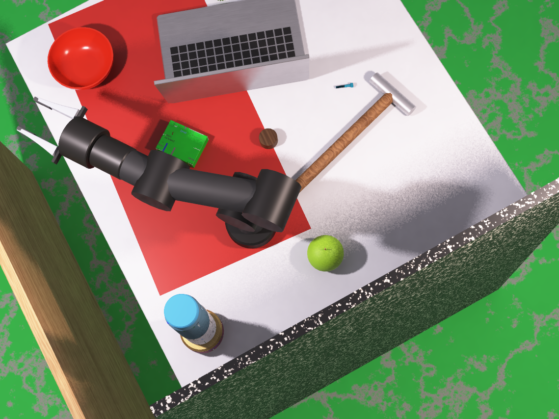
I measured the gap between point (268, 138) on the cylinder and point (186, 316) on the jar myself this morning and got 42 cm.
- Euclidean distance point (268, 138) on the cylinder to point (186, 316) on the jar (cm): 42
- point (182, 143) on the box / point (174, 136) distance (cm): 2
